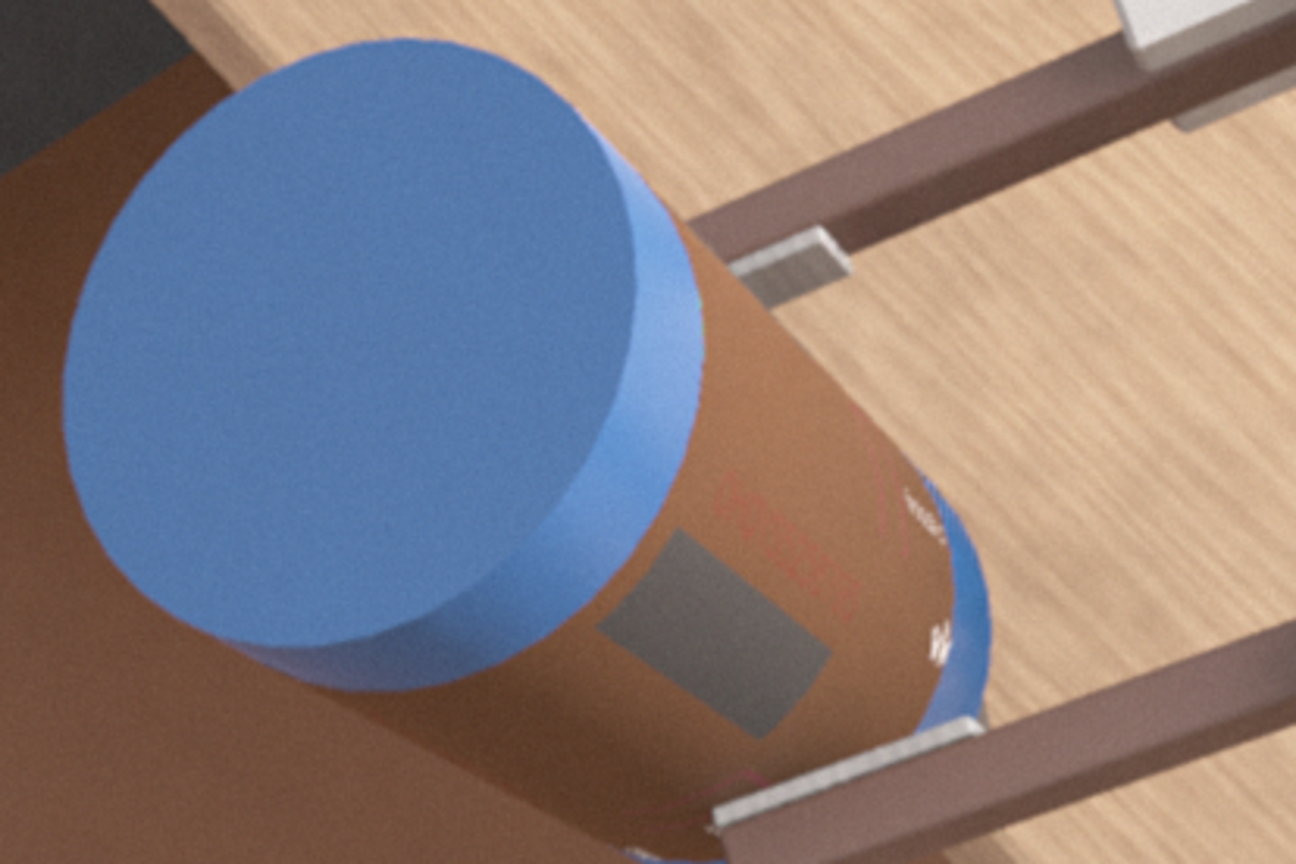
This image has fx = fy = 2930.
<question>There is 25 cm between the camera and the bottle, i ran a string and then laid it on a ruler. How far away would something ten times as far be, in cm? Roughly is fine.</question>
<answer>250</answer>
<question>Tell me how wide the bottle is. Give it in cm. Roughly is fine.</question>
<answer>6</answer>
